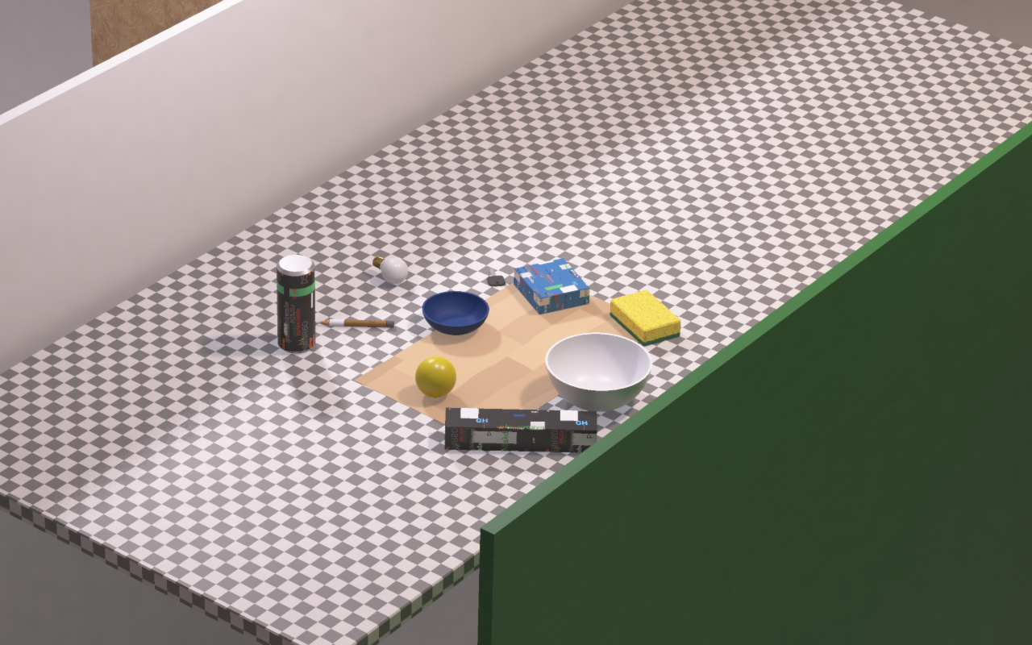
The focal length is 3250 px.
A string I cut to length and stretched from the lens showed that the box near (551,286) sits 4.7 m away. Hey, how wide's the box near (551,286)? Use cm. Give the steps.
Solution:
Distance from the camera = 470.0 cm (your figure)
Edges: (521, 292), (582, 279)
Apparent size = √((582 − 521)² + (292 − 279)²) = 62 px
Actual size = distance from the camera × apparent size / focal length = 470.0 × 62 / 3250 = 9.0 cm
